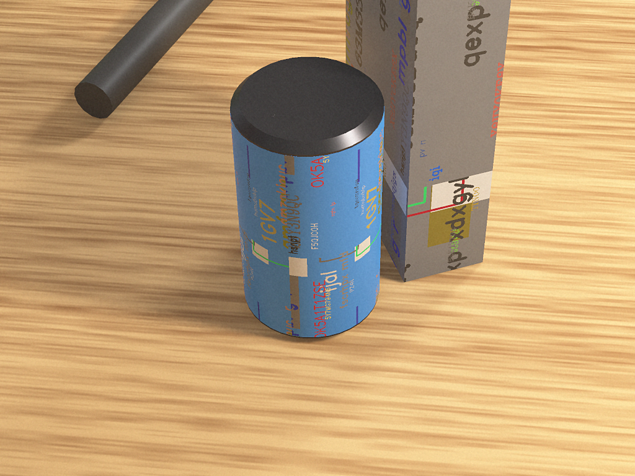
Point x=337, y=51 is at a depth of 77.2 cm.
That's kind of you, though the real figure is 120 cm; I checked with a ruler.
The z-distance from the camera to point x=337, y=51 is 120 cm.
